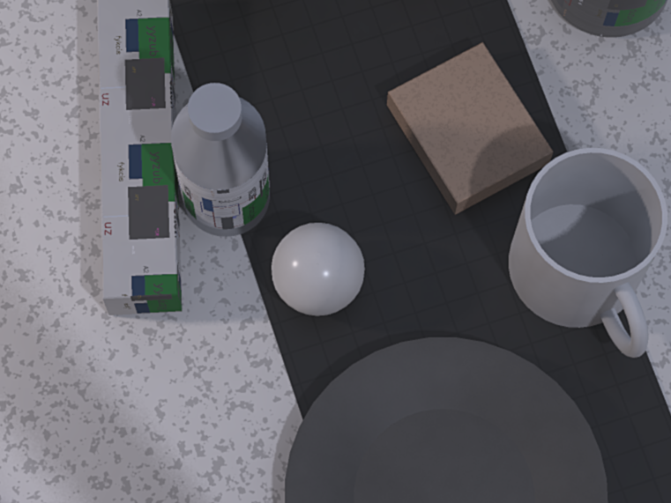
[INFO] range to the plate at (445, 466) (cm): 114.5
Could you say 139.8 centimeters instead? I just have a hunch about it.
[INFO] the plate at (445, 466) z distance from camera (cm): 114.5
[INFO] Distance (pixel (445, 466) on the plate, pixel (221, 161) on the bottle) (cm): 23.3
